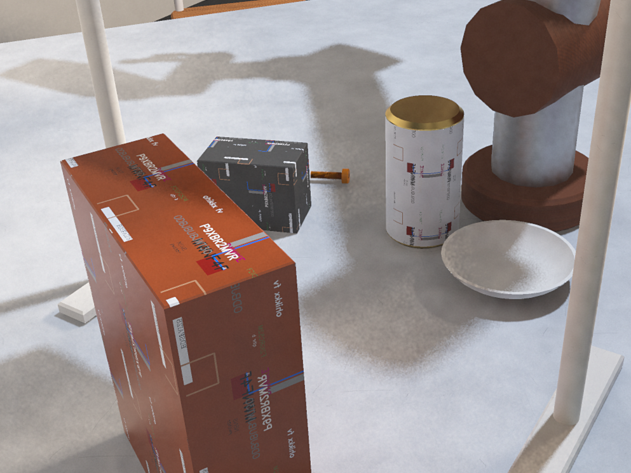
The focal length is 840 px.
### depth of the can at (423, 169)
0.698 metres

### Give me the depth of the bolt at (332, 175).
0.852 metres

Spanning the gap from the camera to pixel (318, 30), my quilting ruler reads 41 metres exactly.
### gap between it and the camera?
It looks closer to 1.264 metres, so I'd double-check that 41 metres.

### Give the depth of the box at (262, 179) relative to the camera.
0.754 metres

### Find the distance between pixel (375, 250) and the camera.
0.746 metres

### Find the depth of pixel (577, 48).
0.675 metres

